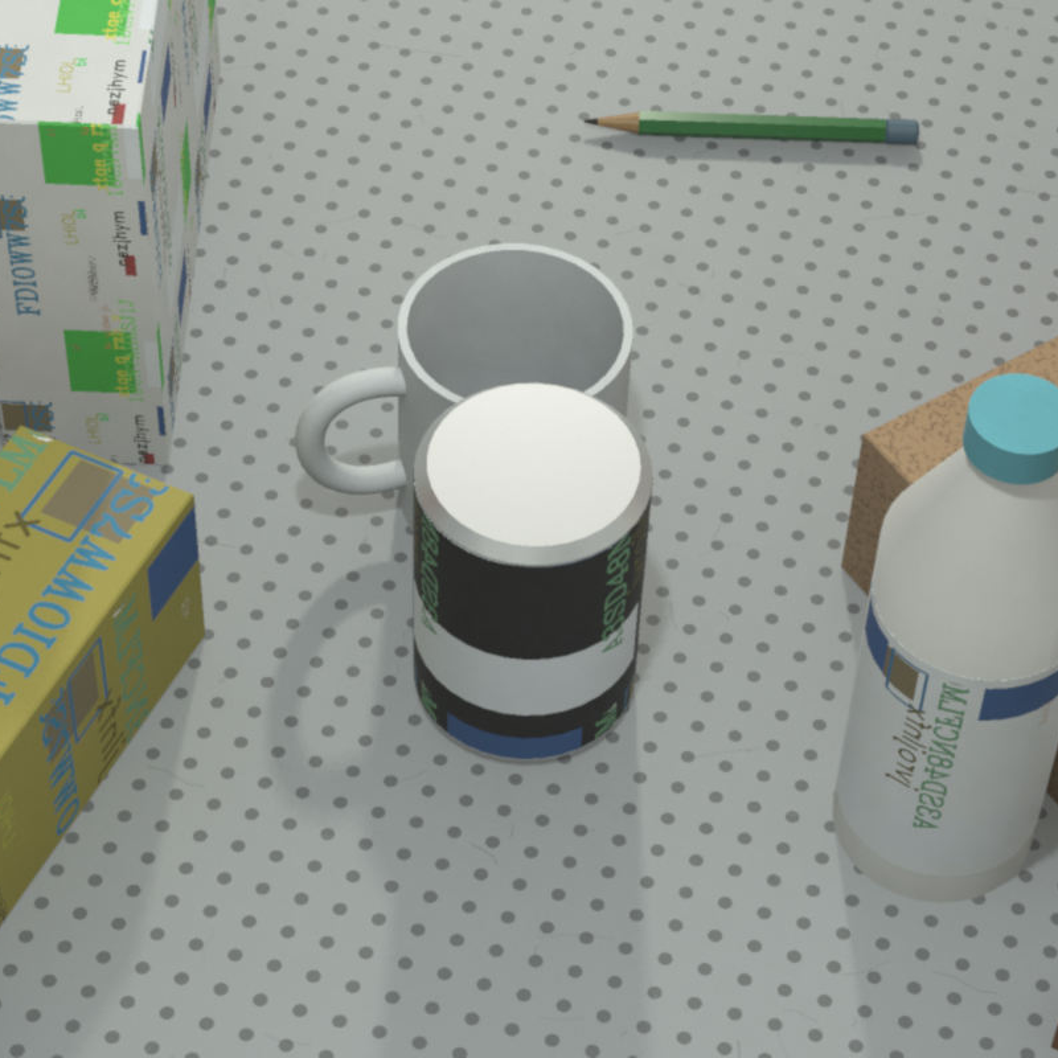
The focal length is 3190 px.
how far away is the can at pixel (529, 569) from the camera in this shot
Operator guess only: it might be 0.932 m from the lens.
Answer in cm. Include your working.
Real size: about 7.2 cm
Opposite edges: (414, 571), (644, 571)
Size in pixels = 644 - 414 = 230 px
Distance from the camera = focal length * real size / size in pixels = 3190 * 7.2 / 230 = 99.9 cm
